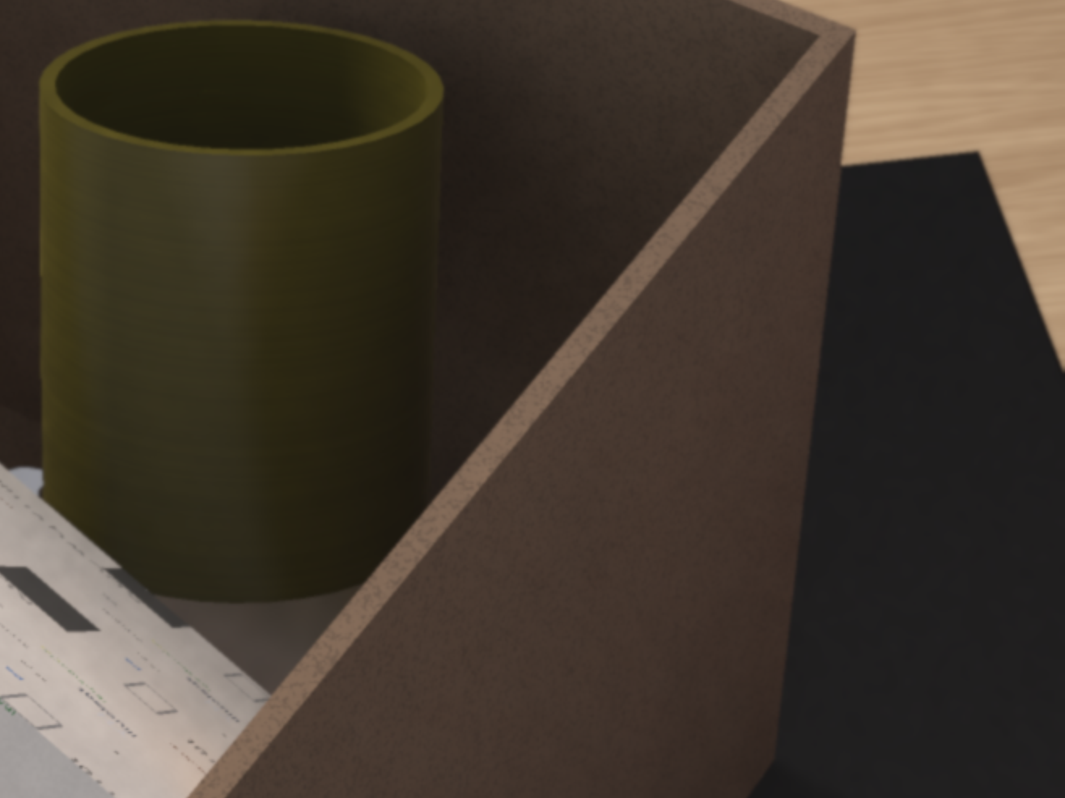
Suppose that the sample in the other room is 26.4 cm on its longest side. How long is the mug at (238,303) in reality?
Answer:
12.1 cm
